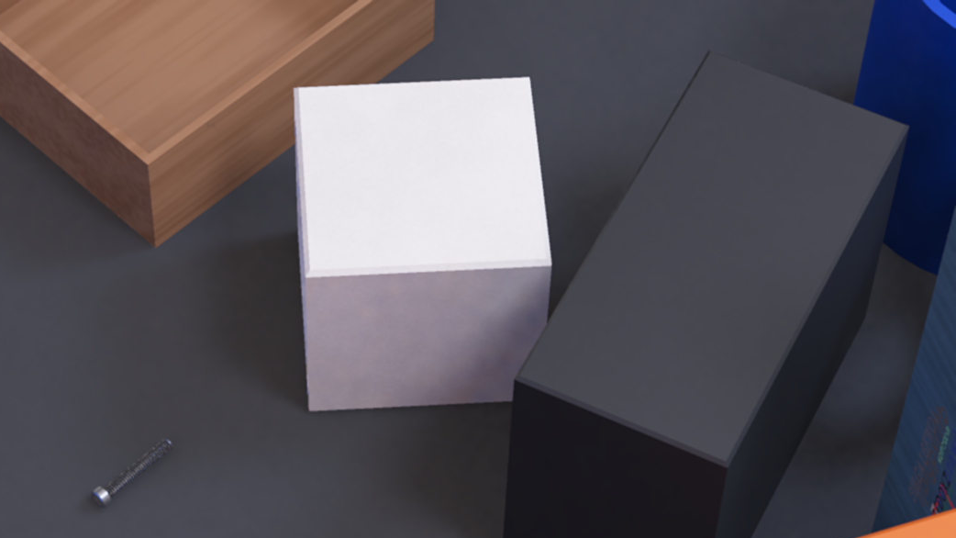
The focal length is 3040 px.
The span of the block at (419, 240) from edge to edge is 5.4 cm.
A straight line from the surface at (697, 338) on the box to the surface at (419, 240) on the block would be 7.1 cm long.
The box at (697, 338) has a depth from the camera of 62.2 cm.
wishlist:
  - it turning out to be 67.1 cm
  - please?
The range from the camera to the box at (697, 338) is 62.2 cm.
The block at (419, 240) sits 65.8 cm from the camera.
